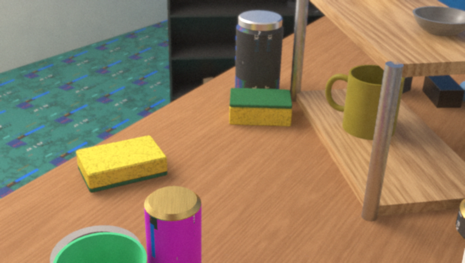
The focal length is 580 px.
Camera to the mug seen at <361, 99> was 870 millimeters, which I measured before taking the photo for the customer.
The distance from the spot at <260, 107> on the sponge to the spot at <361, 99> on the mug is 165 millimeters.
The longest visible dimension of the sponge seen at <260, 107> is 101 millimeters.
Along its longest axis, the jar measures 136 millimeters.
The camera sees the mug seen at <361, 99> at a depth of 870 millimeters.
